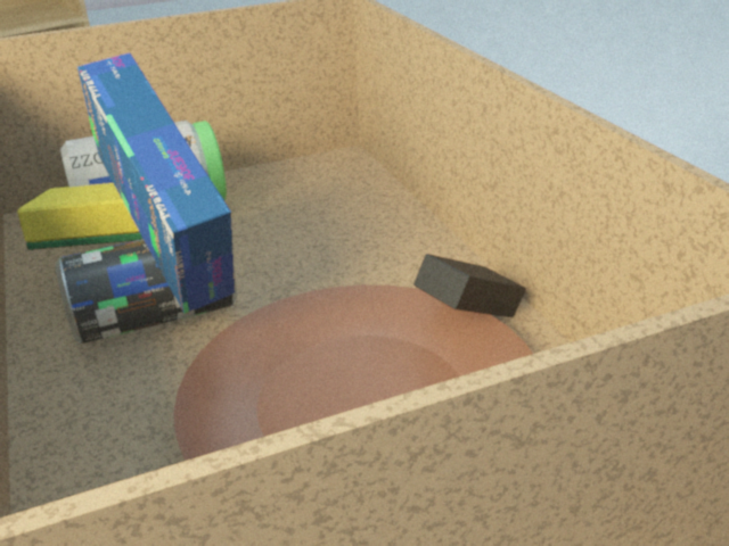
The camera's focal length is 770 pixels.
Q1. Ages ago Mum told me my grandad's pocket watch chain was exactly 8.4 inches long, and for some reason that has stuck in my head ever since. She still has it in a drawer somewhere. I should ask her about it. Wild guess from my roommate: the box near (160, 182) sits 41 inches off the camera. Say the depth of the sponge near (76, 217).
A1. 23.2 inches

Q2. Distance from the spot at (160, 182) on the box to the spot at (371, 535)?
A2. 11 inches

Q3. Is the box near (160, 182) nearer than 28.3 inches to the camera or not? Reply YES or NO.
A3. YES

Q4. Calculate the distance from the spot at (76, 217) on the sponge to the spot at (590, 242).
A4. 14.9 inches

